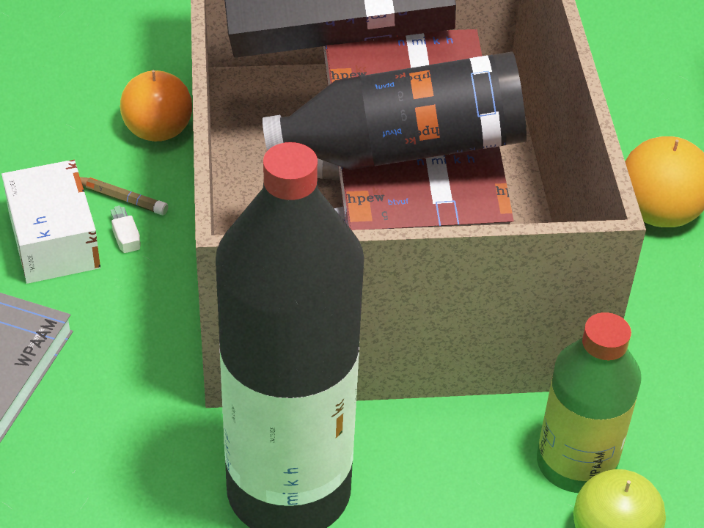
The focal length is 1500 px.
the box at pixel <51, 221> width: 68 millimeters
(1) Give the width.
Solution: 68 millimeters
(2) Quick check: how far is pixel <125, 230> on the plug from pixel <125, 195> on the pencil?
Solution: 52 millimeters
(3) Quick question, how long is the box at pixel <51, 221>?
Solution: 107 millimeters
